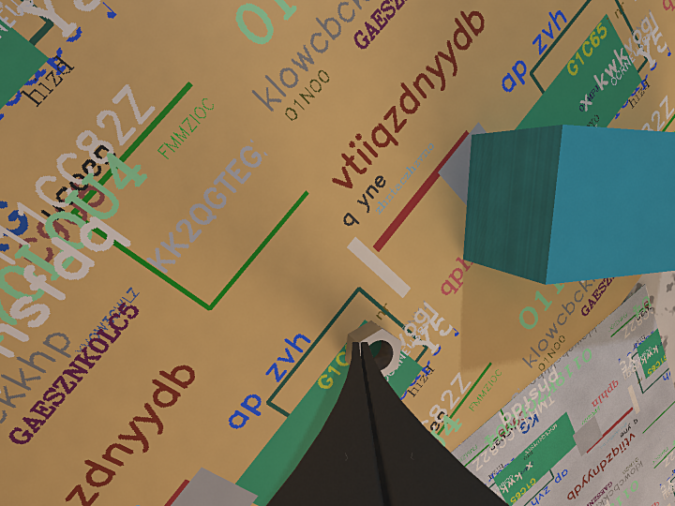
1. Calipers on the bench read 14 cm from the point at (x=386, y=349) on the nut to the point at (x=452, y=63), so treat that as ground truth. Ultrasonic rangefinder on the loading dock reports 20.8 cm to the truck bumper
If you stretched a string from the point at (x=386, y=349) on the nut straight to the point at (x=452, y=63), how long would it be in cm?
14 cm
